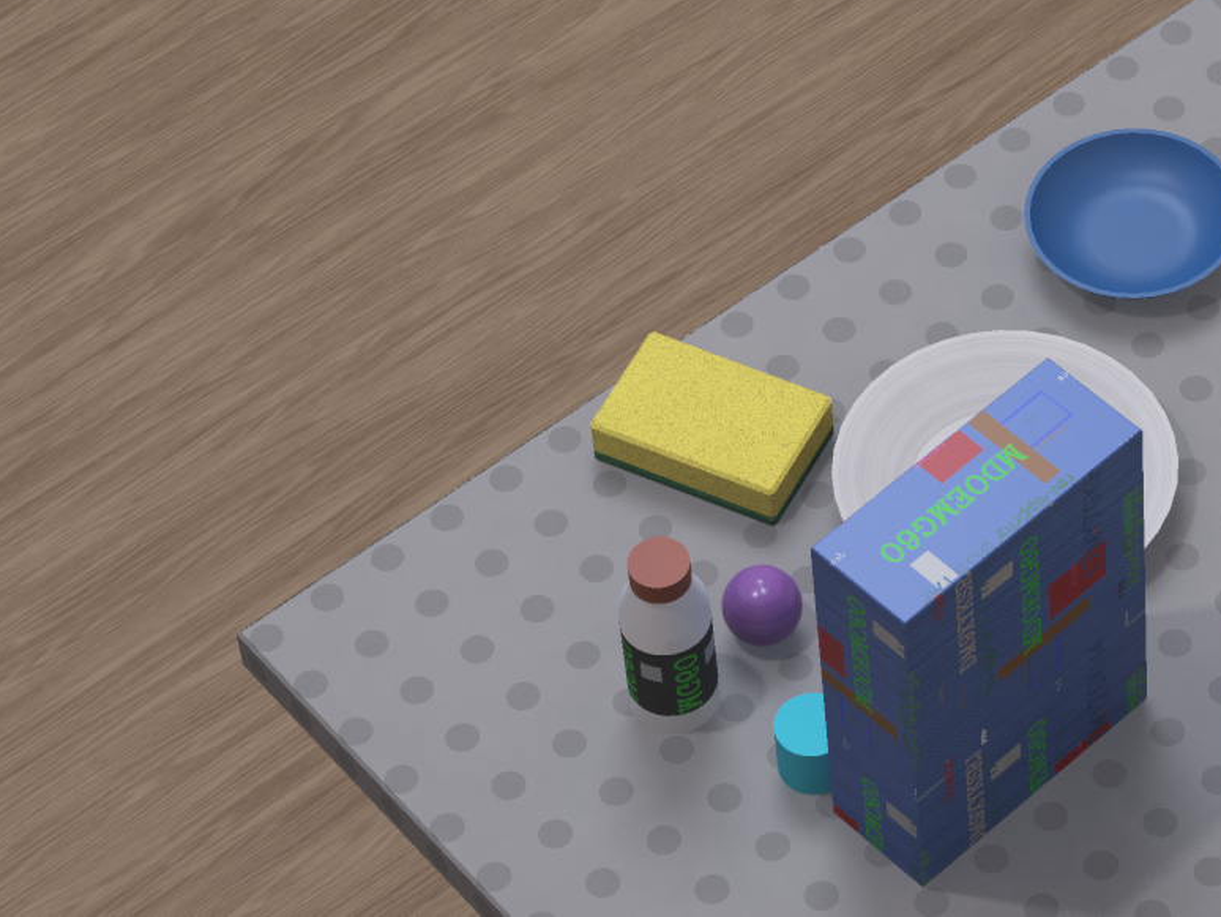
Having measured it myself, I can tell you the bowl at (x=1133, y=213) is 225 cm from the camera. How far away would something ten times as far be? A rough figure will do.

2250 cm

